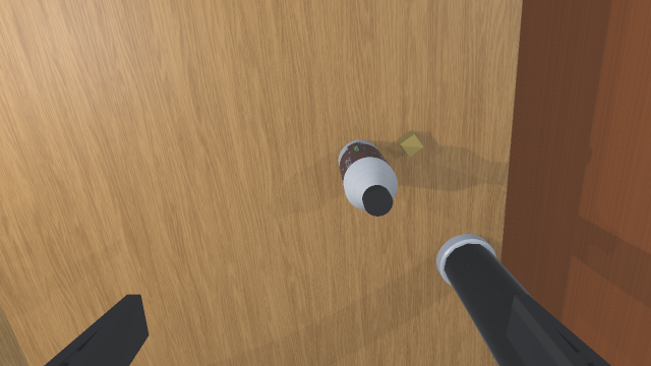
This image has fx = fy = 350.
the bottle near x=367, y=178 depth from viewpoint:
38.1cm.
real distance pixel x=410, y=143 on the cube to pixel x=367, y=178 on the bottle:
13.5cm.
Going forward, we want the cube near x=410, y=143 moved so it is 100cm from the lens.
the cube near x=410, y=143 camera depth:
48.4cm.
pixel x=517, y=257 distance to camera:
108.2cm.
